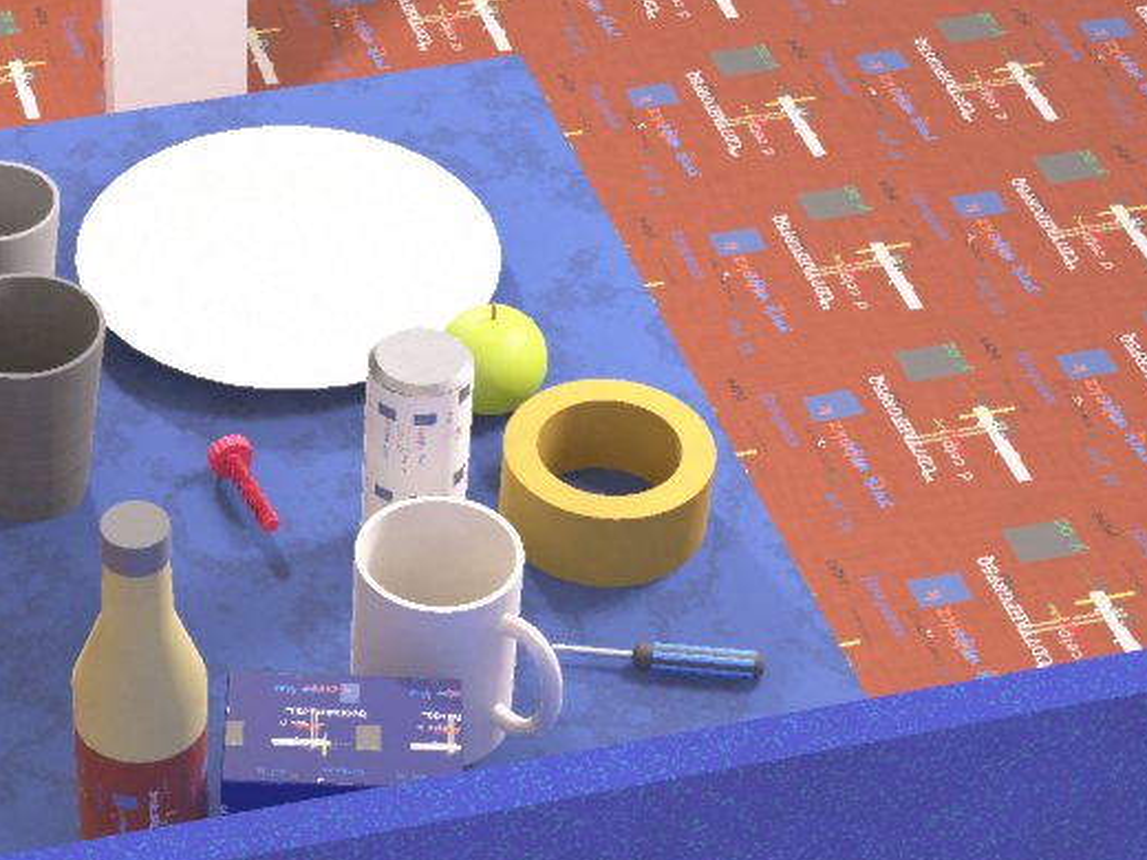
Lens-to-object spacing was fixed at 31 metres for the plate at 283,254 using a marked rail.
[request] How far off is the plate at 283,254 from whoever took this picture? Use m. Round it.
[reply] Roughly 1.9 metres. The 31 metres figure must have the wrong number or unit.
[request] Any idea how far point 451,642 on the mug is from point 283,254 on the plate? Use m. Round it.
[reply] approx. 0.4 metres
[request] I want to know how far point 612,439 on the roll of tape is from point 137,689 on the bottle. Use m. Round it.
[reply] approx. 0.4 metres
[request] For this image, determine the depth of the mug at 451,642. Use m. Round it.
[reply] approx. 1.5 metres
